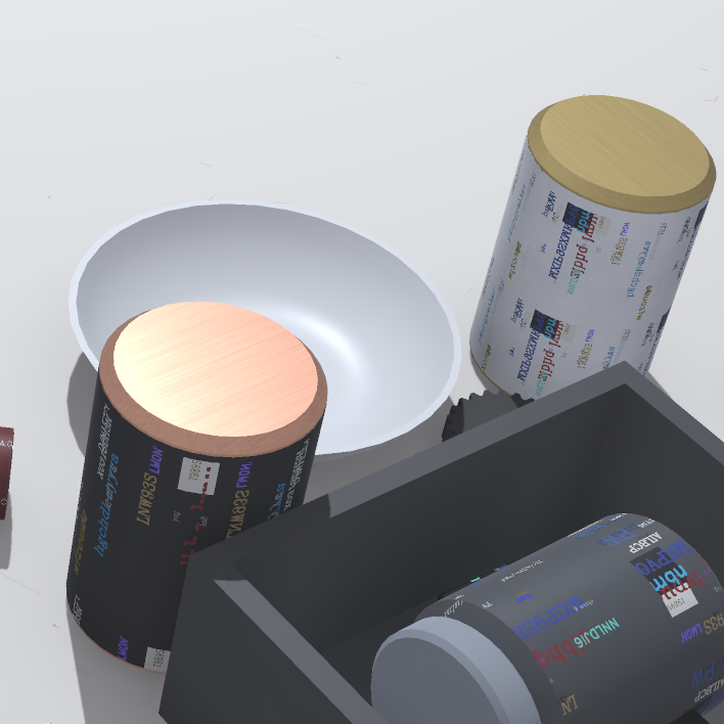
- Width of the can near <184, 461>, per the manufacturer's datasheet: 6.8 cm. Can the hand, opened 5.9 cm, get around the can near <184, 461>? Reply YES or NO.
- NO
